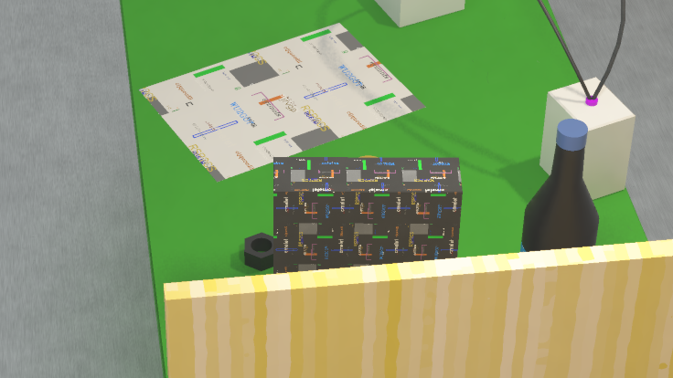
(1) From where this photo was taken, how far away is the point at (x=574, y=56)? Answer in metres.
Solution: approx. 3.61 meters
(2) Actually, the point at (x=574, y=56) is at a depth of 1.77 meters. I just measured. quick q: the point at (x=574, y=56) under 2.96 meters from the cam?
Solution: yes
